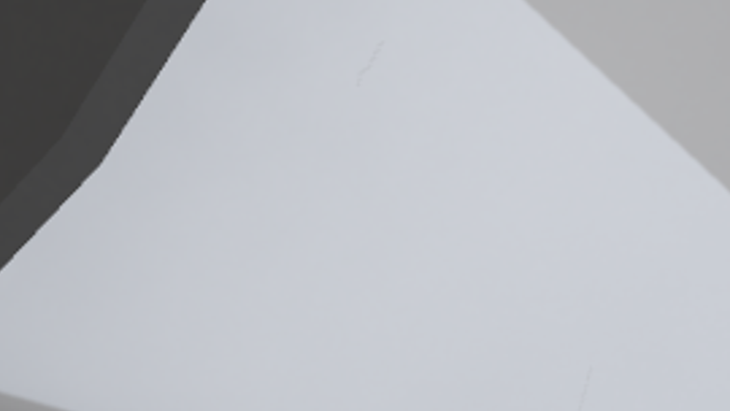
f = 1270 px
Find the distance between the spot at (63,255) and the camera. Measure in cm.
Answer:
10.6 centimetres
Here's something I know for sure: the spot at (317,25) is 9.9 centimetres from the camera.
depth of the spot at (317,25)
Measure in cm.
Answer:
9.9 centimetres
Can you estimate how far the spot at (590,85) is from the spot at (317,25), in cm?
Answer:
2.2 centimetres
